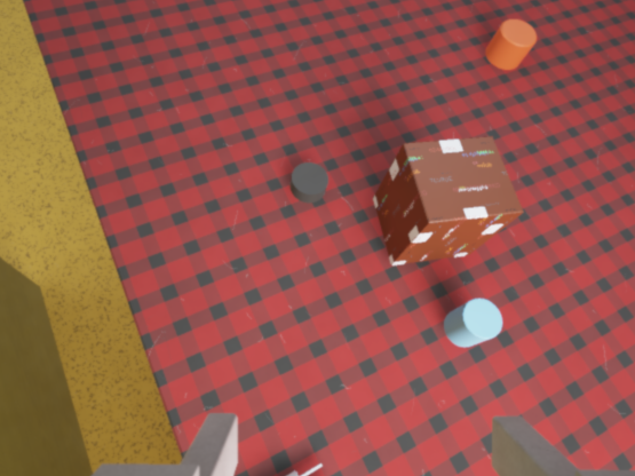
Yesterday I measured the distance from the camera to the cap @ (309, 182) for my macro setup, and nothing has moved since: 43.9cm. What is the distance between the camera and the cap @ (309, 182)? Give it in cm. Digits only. 43.9
